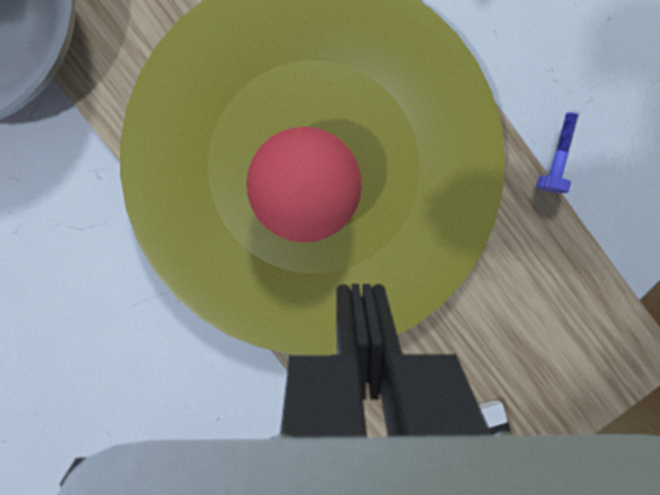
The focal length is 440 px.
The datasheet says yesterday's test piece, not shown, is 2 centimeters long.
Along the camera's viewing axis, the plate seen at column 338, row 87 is 28.1 centimeters out.
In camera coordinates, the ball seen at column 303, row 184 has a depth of 22 centimeters.
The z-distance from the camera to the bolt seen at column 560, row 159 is 27.8 centimeters.
